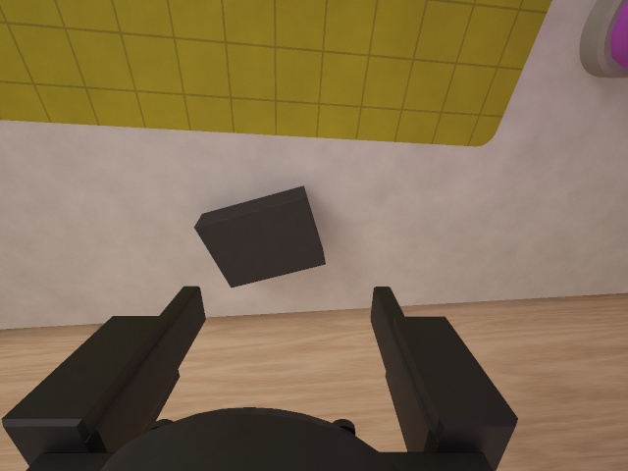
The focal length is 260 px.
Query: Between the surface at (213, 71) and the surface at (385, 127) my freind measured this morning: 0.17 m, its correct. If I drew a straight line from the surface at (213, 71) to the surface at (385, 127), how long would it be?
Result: 0.17 m
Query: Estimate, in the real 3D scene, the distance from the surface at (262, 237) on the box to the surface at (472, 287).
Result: about 0.339 m
